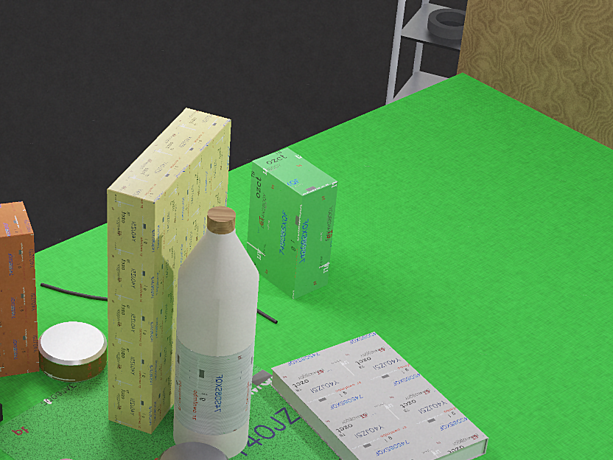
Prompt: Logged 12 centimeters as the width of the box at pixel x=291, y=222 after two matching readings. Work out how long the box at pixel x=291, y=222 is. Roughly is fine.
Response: Approximately 19 centimeters

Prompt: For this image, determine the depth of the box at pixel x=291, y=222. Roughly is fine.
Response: Approximately 199 centimeters

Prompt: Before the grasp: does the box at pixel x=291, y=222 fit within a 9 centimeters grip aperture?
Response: No

